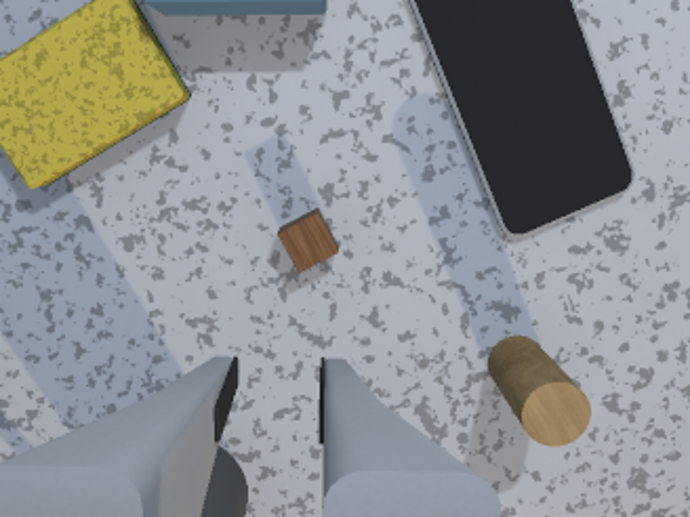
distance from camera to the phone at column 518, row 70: 16 inches
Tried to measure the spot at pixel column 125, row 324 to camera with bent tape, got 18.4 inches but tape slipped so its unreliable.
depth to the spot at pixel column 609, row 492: 18.2 inches
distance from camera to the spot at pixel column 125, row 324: 17.1 inches
